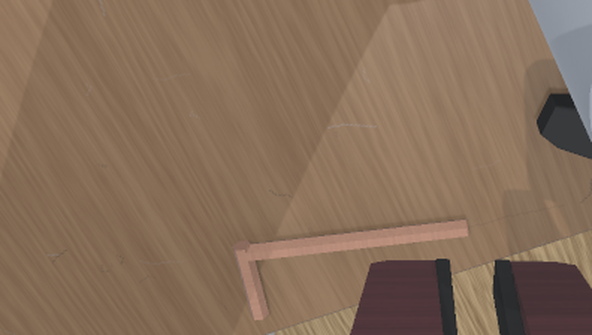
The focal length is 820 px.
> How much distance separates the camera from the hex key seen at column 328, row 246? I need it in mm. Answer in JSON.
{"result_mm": 266}
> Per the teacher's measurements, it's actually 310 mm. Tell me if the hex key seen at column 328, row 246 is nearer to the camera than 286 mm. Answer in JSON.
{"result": false}
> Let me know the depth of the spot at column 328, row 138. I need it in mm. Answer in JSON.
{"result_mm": 294}
